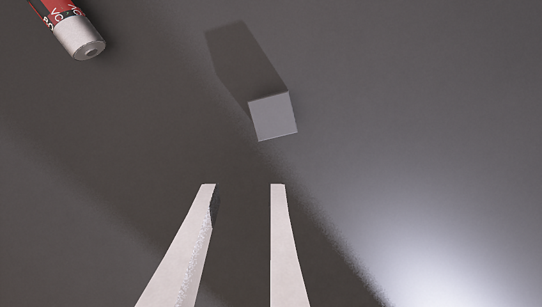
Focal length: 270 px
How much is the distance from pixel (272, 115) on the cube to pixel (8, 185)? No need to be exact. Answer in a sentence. The direct distance between pixel (272, 115) on the cube and pixel (8, 185) works out to 21 centimeters.
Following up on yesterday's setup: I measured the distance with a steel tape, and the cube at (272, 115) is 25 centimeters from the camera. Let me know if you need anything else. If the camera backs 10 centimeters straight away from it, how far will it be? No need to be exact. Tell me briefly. Going by the figure you gave, it's 35 centimeters.
